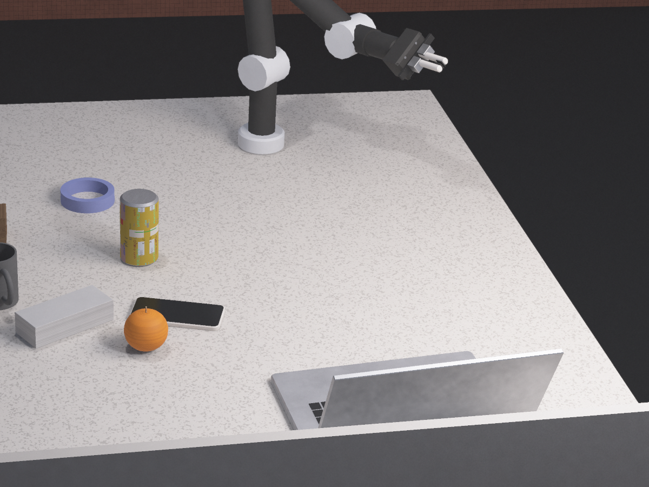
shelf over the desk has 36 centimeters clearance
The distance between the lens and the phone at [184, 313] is 266 centimeters.
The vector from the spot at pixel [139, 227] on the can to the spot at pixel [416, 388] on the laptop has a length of 72 centimeters.
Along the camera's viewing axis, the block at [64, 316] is 257 centimeters out.
